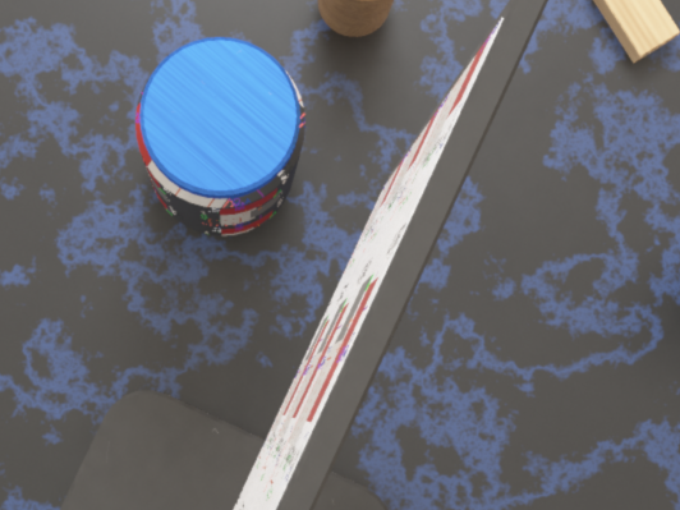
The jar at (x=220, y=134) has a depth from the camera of 649 millimeters.
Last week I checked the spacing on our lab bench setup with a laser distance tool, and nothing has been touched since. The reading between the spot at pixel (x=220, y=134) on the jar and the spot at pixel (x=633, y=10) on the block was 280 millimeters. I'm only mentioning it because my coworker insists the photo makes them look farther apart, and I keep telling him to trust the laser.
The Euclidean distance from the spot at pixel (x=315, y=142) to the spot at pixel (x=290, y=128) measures 143 millimeters.
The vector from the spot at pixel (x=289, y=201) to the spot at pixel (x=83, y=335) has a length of 138 millimeters.
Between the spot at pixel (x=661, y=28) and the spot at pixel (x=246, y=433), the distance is 327 millimeters.
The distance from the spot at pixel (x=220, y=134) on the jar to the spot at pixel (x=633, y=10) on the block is 280 millimeters.
